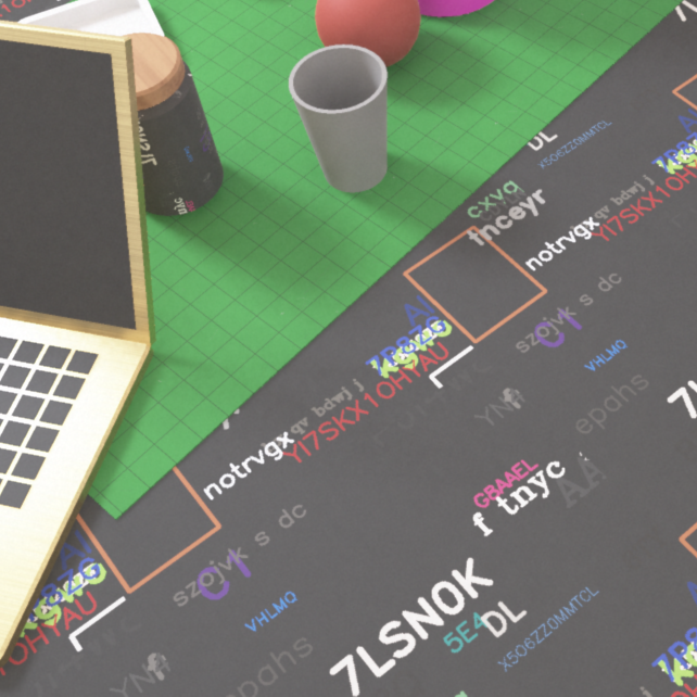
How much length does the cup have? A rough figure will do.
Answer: 10 centimetres or so.
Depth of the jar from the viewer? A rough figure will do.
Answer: Looks like 75 centimetres.
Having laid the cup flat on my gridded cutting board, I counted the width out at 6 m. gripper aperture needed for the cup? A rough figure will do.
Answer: About 6 centimetres, going by the photo. Is 6 m a typo?
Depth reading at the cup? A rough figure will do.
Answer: 76 centimetres from the camera.
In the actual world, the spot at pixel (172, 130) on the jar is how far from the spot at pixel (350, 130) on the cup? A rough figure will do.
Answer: Somewhere around 12 centimetres.
